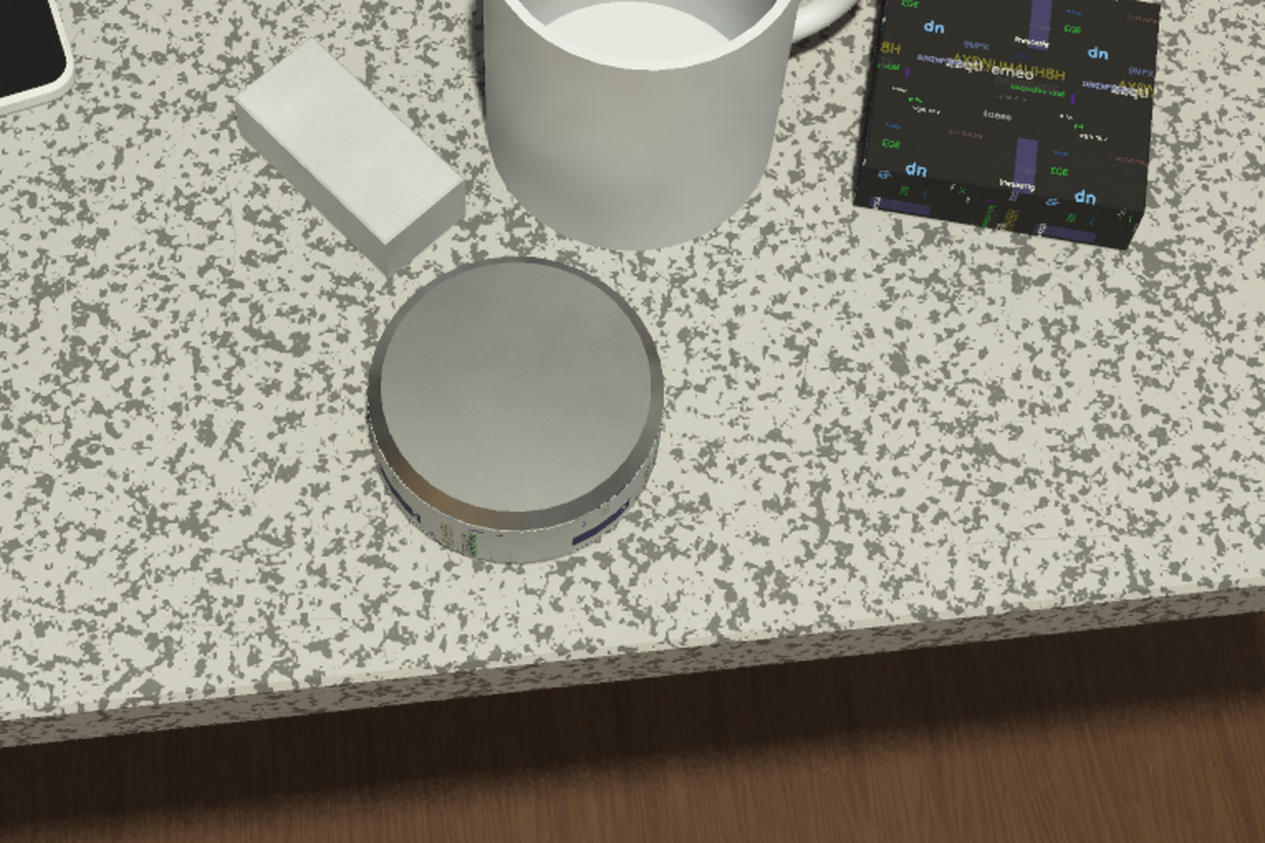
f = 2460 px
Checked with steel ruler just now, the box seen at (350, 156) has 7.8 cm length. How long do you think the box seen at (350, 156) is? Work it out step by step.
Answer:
Physical size = 7.8 cm (from the question)
No estimate is needed, so the answer is 7.8 cm.
